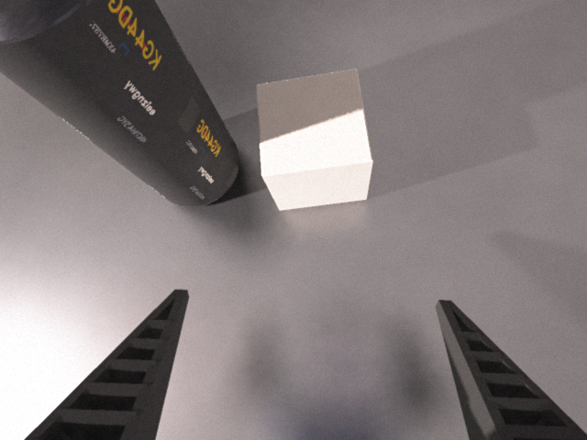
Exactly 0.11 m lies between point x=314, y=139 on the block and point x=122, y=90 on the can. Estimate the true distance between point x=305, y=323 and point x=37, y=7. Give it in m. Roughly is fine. 0.22
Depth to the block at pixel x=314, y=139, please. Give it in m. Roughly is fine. 0.23
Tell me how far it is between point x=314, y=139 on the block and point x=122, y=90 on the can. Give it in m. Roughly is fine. 0.11
